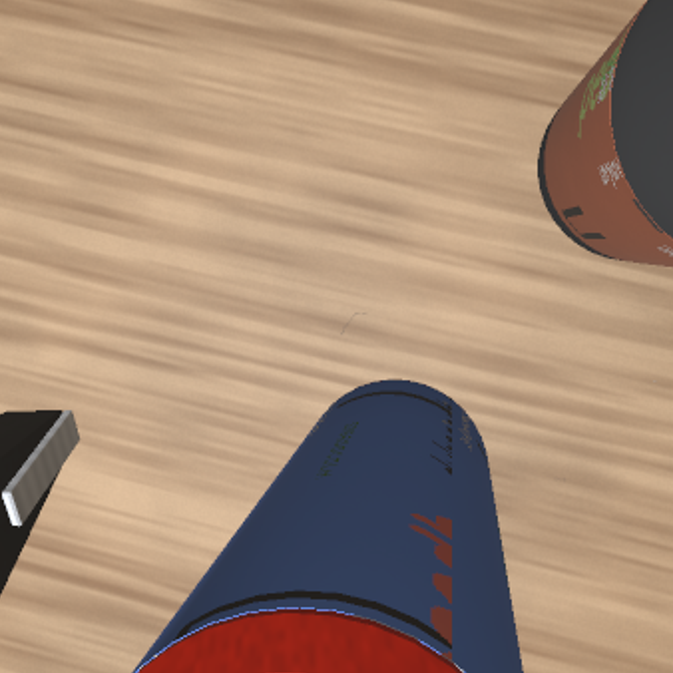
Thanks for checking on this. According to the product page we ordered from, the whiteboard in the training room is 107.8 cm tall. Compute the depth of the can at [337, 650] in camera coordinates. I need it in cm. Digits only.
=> 7.6
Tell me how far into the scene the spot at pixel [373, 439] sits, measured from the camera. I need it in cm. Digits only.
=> 14.3
